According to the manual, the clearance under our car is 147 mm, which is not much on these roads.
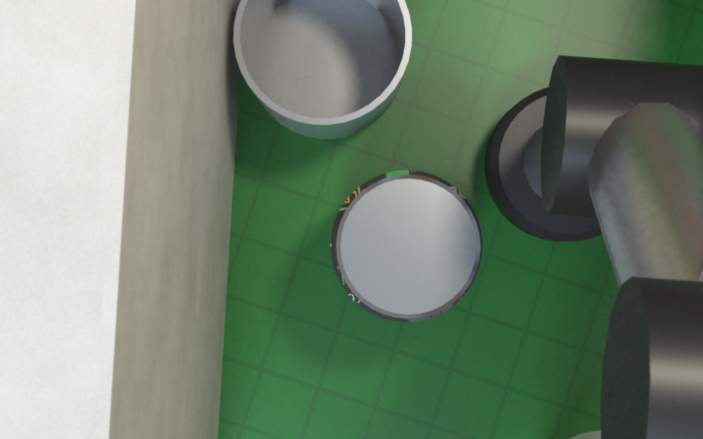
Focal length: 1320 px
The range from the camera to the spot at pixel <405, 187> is 588 mm.
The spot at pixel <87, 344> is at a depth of 365 mm.
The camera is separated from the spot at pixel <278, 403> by 692 mm.
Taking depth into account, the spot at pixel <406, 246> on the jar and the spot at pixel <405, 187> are 26 mm apart.
